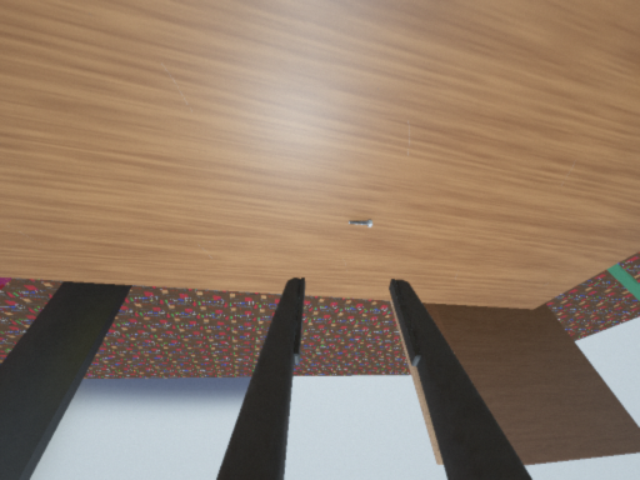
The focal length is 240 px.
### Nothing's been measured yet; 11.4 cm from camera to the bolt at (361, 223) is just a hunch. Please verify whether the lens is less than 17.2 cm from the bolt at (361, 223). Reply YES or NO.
NO

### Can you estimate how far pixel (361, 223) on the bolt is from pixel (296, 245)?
About 7.3 cm

